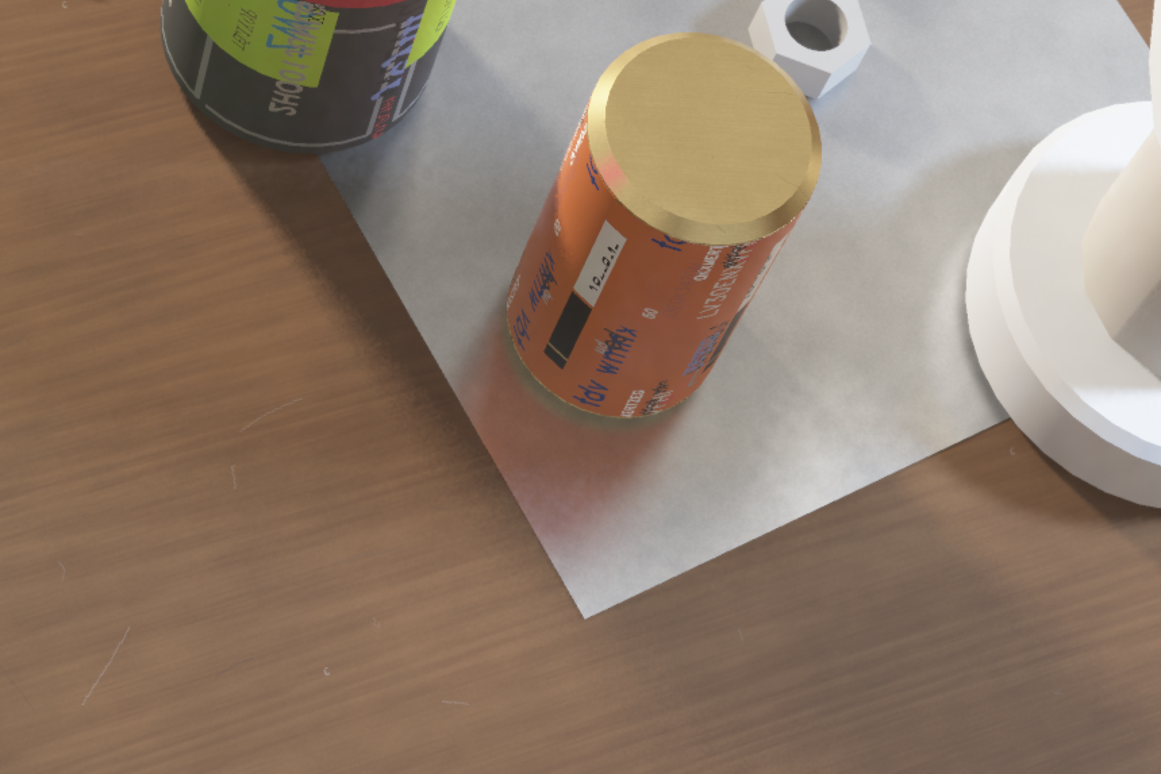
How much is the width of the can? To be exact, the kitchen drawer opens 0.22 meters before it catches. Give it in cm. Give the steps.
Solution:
Depth ≈ 96.2 cm
Opposite edges: (557, 174), (764, 277)
Span in pixels = √((764 - 557)² + (277 - 174)²) = 231 px
Focal length ≈ 3470 px
Real span = depth · span in pixels / focal length = 96.2 · 231 / 3470 = 6.4 cm
